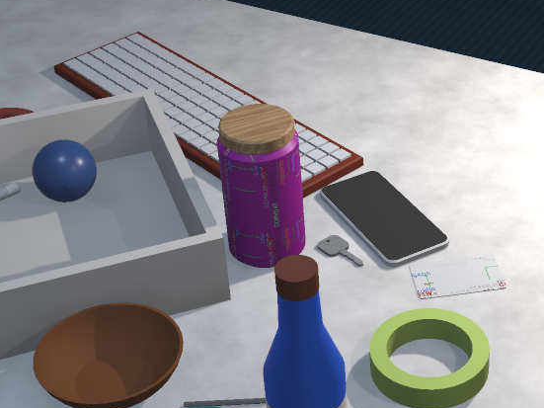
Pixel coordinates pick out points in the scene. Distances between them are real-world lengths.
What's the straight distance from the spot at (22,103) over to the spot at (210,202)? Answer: 33.5 cm.
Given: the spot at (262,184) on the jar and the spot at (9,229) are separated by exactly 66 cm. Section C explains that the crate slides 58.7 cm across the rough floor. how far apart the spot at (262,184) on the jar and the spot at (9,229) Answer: 66 cm.
